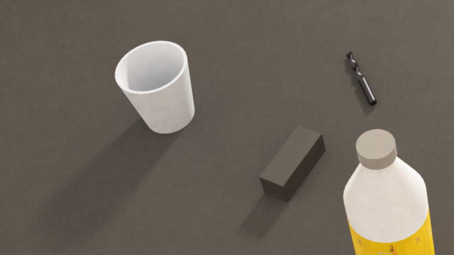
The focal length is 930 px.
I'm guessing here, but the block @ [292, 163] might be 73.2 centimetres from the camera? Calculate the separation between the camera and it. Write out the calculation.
Actual size ≈ 3.9 cm
Endpoints: (278, 152), (308, 174)
Size in pixels = √((308 − 278)² + (174 − 152)²) = 37 px
Depth = focal length × actual size ÷ size in pixels = 930 × 3.9 ÷ 37 = 98.0 cm
